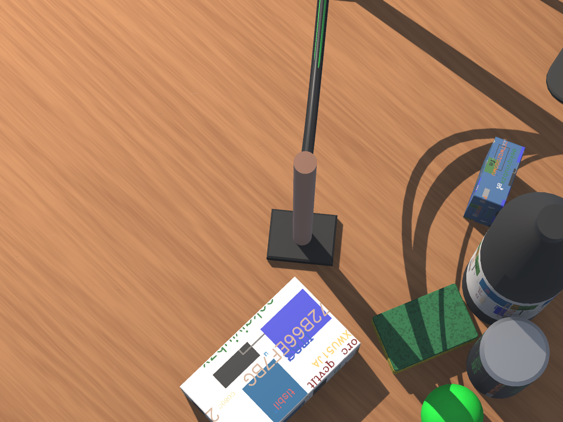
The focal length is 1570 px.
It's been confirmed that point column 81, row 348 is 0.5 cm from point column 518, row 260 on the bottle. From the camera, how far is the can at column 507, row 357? Maybe 1.5 meters.
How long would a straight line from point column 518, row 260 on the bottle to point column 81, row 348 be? That 0.5 cm doesn't fit this picture. I'd estimate 0.5 meters.
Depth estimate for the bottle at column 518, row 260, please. I'd estimate 1.4 meters.
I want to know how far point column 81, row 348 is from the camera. I'd estimate 1.6 meters.
